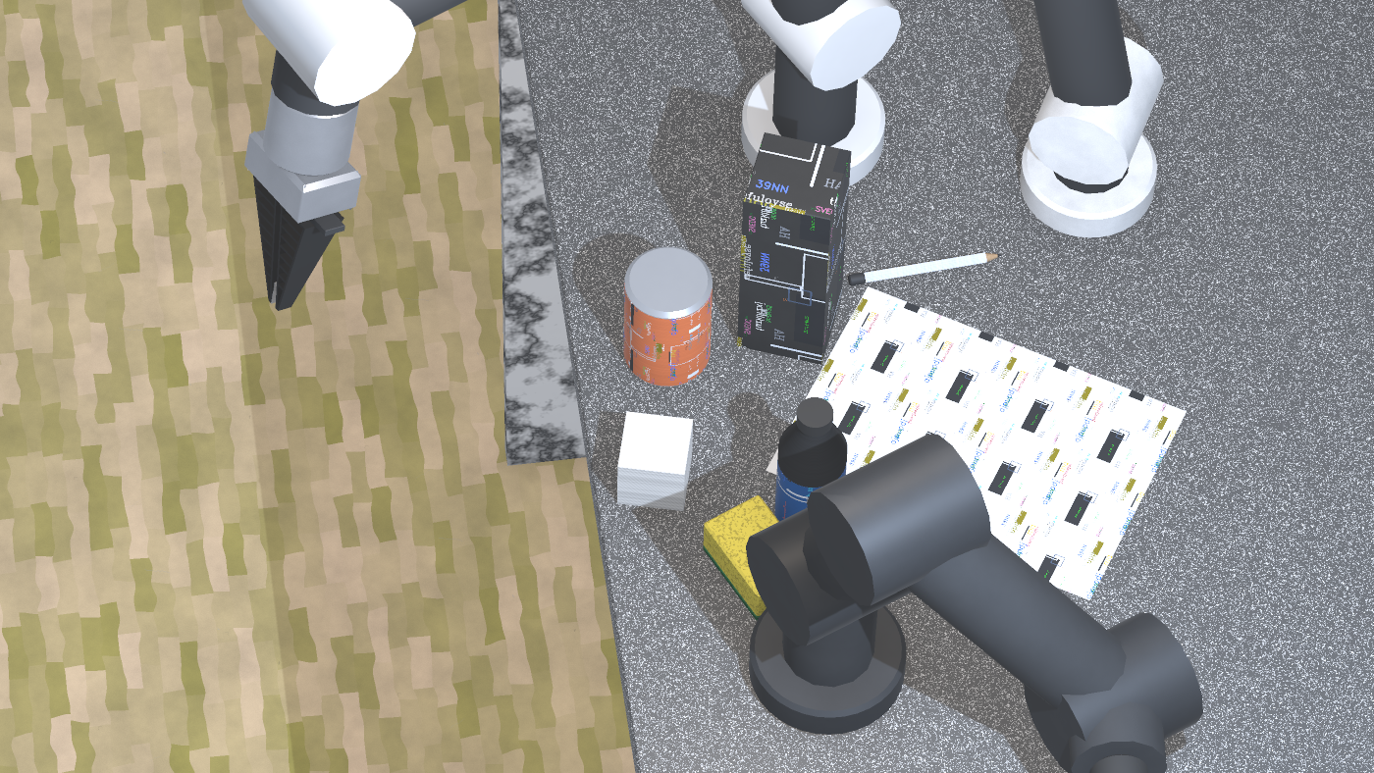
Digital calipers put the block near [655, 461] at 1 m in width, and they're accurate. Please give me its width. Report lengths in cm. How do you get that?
1 m can't be right, so I'll go by the picture.
Distance ≈ 493.2 cm
Endpoints: (619, 457), (690, 465)
Apparent size = √((690 - 619)² + (465 - 457)²) = 71 px
Focal length ≈ 5930 px
True size = distance × apparent size / focal length = 493.2 × 71 / 5930 = 5.9 cm
